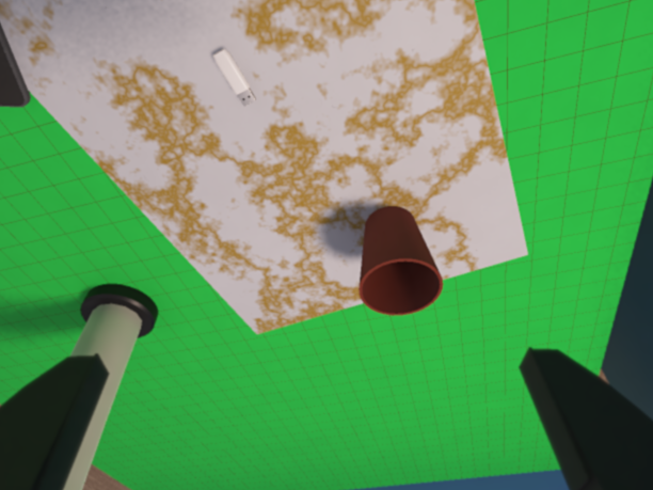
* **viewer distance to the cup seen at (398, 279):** 457 mm
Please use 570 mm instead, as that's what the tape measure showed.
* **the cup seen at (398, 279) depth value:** 570 mm
